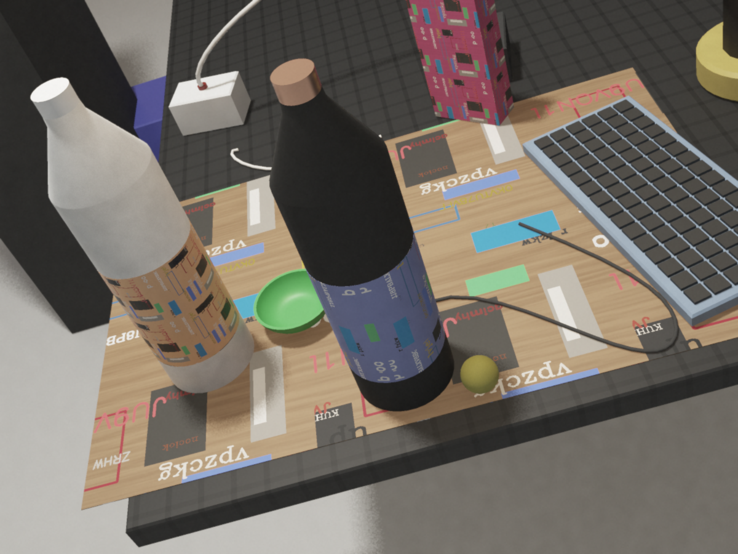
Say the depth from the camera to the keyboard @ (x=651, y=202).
Approx. 81.8cm.

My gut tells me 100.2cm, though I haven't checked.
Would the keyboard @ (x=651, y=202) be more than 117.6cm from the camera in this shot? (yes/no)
No.

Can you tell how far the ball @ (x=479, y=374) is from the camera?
Approx. 71.4cm.

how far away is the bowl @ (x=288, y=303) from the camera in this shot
Approx. 87.3cm.

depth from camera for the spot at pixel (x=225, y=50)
Approx. 131.5cm.

